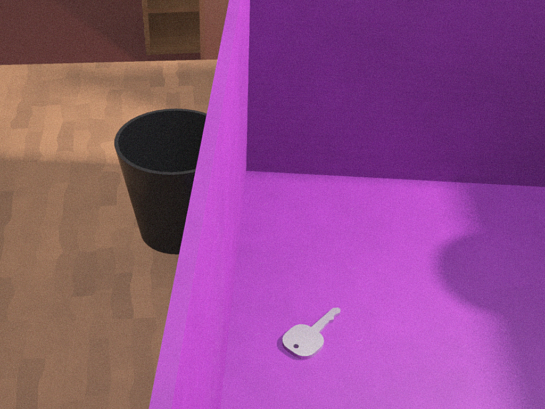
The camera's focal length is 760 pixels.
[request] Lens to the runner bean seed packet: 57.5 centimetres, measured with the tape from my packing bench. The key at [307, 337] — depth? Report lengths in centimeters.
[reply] 54.1 centimetres
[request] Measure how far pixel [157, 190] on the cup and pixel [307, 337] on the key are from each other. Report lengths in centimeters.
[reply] 15.3 centimetres
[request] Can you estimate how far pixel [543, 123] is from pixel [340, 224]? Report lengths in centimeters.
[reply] 19.7 centimetres
